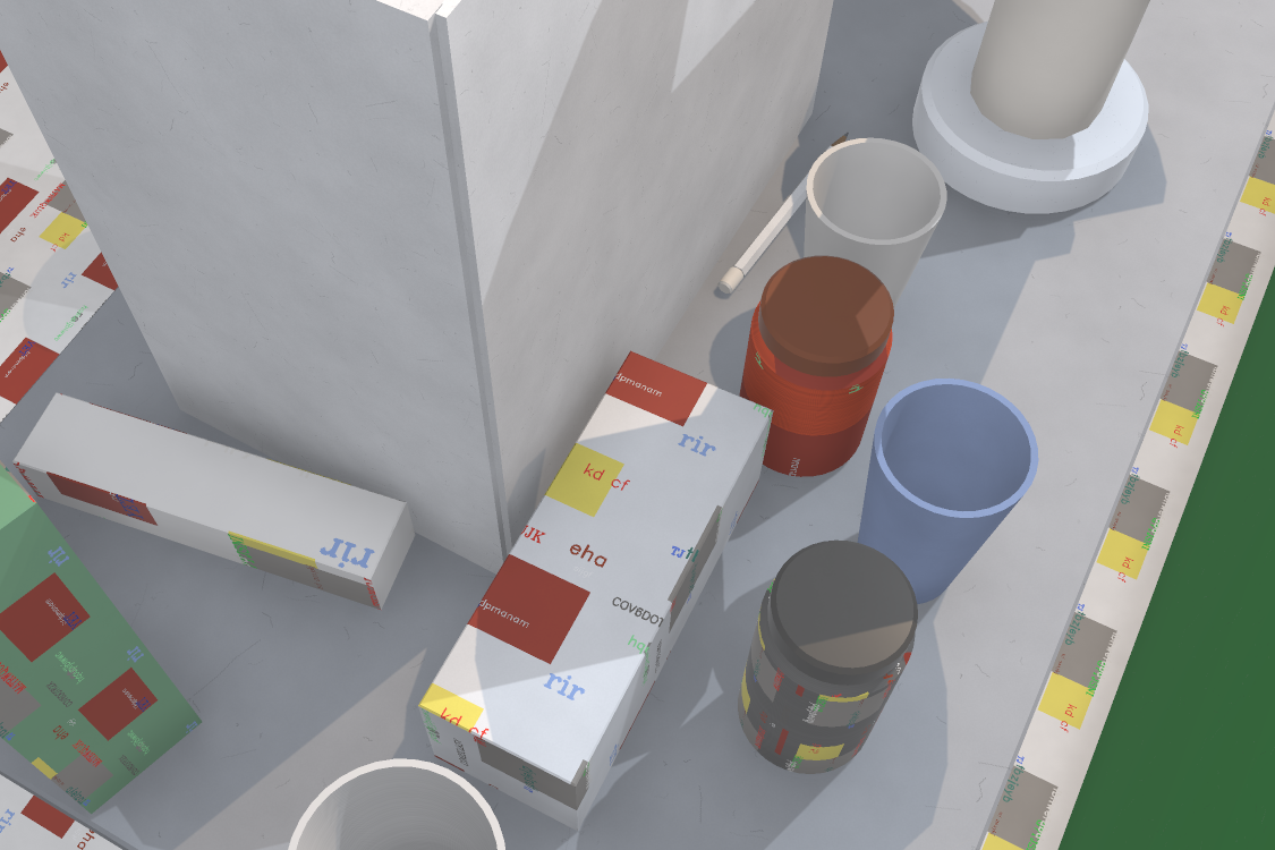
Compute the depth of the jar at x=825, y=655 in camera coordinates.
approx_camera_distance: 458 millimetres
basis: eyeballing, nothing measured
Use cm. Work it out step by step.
Real size ≈ 5.6 cm
Edges: (758, 623), (892, 690)
Size in pixels = √((892 - 758)² + (690 - 623)²) = 150 px
Focal length ≈ 1380 px
Distance from the camera = focal length · real size / size in pixels = 1380 · 5.6 / 150 = 51.5 cm
